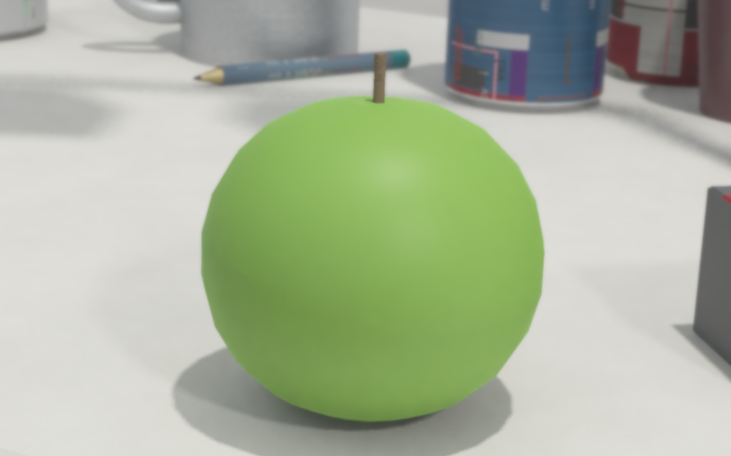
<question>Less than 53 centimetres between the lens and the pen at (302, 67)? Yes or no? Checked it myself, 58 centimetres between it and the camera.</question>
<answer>No</answer>
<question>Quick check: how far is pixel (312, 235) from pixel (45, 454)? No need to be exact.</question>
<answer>It comes to 6 centimetres.</answer>
